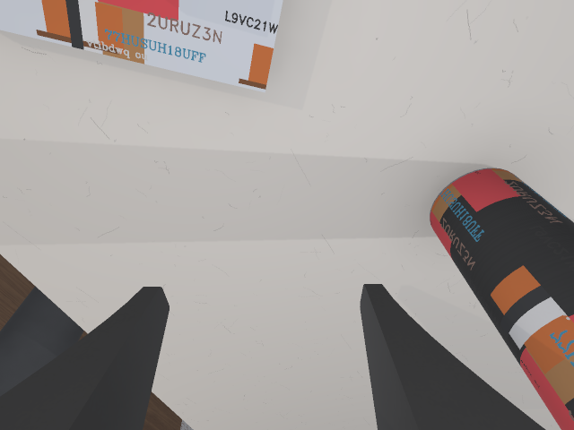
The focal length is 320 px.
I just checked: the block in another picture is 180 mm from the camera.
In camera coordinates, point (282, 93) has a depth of 152 mm.
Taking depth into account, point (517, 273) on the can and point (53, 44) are 216 mm apart.
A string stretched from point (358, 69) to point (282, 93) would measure 37 mm.
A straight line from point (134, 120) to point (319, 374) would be 276 mm long.
